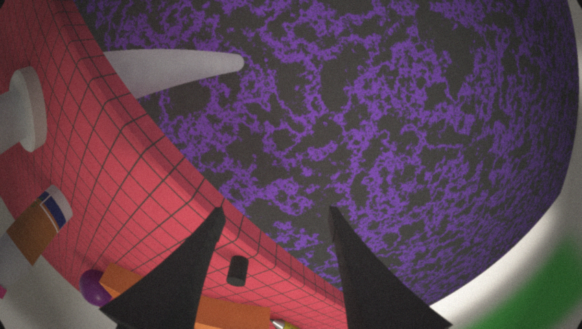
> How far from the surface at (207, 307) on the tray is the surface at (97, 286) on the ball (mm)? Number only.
207
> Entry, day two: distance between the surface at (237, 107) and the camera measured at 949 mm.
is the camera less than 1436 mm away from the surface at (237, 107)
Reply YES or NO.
YES
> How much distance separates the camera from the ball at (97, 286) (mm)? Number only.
162
